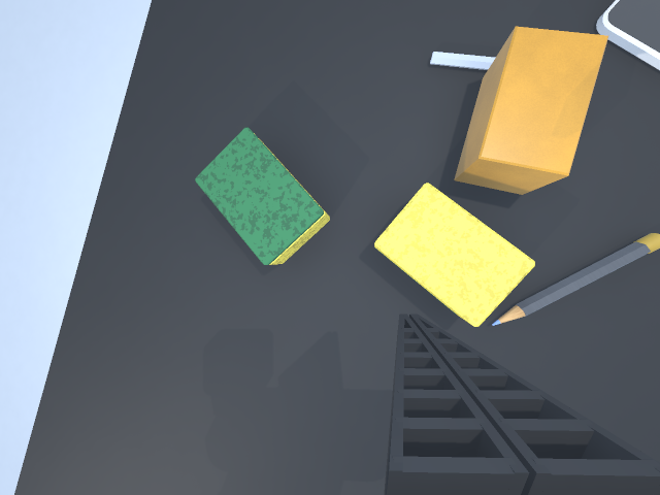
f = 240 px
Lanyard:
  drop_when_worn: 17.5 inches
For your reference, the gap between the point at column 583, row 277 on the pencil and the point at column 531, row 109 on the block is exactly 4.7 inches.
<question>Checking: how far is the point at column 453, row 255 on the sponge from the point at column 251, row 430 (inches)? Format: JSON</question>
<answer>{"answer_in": 8.8}</answer>
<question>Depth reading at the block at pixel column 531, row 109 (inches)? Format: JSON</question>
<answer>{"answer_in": 5.6}</answer>
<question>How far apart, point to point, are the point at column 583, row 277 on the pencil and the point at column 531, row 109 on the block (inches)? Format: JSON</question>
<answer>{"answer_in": 4.7}</answer>
